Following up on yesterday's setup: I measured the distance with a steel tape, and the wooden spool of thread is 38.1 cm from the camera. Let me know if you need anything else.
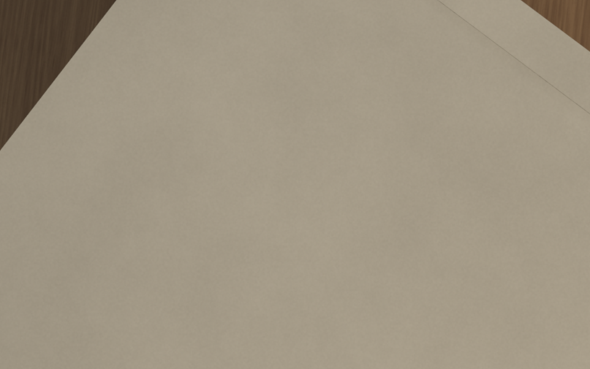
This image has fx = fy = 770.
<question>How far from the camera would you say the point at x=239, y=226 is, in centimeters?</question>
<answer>Around 20.2 cm.</answer>
